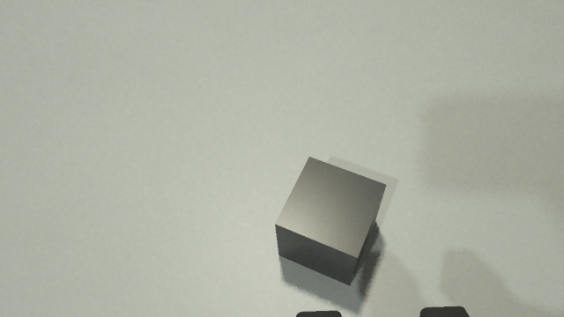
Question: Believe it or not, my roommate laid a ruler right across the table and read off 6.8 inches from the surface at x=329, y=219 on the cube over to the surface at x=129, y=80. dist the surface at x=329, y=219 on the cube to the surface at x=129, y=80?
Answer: 6.8 inches.

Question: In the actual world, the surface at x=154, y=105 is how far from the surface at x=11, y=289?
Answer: 5 inches.

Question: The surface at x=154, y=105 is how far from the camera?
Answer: 11.4 inches.

